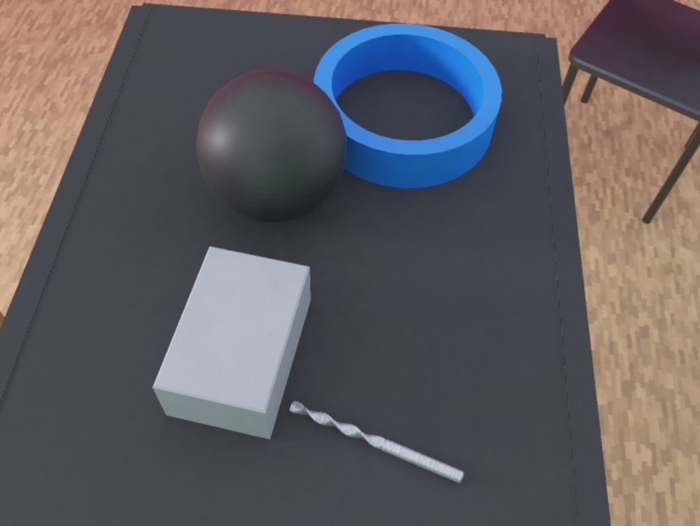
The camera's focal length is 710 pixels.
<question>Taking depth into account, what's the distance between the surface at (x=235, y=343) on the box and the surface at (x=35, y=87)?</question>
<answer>255 centimeters</answer>
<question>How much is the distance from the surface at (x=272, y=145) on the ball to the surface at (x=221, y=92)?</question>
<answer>4 centimeters</answer>
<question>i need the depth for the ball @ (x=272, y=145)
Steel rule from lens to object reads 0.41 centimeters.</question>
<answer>0.41 centimeters can't be right. It looks like about 28 centimeters.</answer>
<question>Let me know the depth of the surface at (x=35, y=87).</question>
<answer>249 centimeters</answer>
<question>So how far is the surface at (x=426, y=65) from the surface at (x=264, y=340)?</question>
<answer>20 centimeters</answer>
